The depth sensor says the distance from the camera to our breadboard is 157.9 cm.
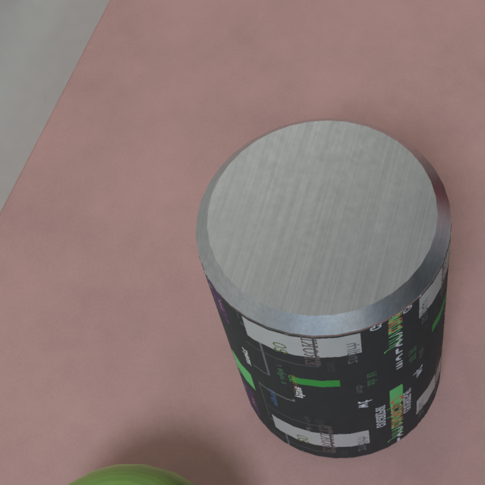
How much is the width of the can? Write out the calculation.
Distance ≈ 29.2 cm
Edge pixels: (207, 278), (445, 296)
Apparent span = √((445 - 207)² + (296 - 278)²) = 239 px
Focal length ≈ 1010 px
Physical span = distance × apparent span / focal length = 29.2 × 239 / 1010 = 6.9 cm
